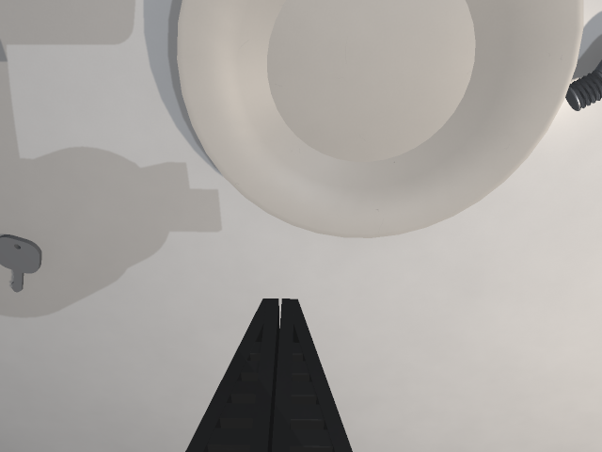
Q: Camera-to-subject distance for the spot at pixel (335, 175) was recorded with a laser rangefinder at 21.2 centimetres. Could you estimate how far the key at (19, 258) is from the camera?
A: 25 centimetres.
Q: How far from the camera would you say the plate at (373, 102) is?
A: 19.5 centimetres.
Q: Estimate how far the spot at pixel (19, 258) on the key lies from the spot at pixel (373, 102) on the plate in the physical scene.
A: 21.4 centimetres.
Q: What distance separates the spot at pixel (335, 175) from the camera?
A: 21.2 centimetres.
